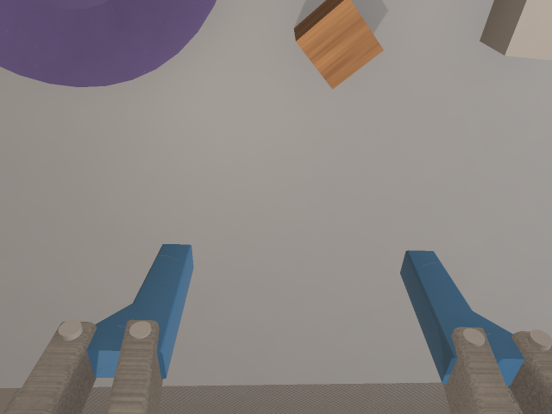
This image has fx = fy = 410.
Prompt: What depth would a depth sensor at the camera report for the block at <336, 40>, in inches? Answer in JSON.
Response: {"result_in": 10}

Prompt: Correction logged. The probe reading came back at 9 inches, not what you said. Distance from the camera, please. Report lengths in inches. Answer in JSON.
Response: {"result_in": 9}

